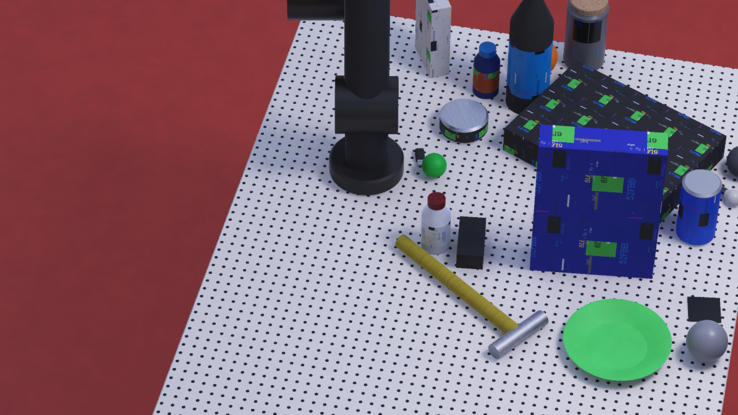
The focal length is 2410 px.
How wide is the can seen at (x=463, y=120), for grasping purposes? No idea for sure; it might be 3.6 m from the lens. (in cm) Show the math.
Distance ≈ 418.2 cm
Edge pixels: (439, 120), (487, 120)
Apparent size = 487 - 439 = 48 px
Actual size = distance * apparent size / focal length = 418.2 * 48 / 2410 = 8.3 cm
